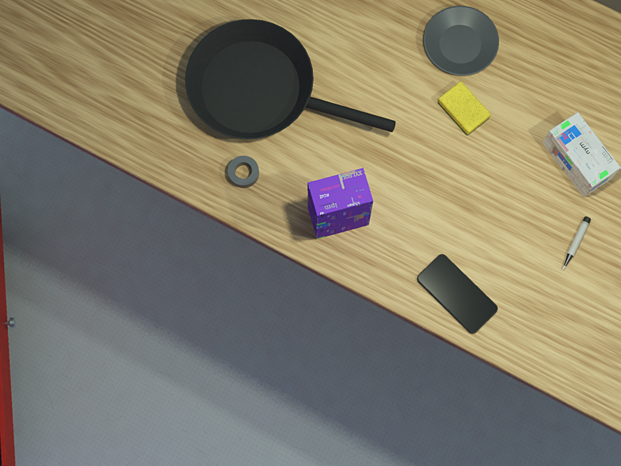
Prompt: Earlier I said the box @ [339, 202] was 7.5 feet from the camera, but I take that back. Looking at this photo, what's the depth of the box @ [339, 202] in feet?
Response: 6.5

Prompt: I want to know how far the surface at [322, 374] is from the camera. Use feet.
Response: 9.7

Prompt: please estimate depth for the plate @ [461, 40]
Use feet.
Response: 7.3

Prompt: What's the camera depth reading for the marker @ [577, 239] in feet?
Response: 6.9

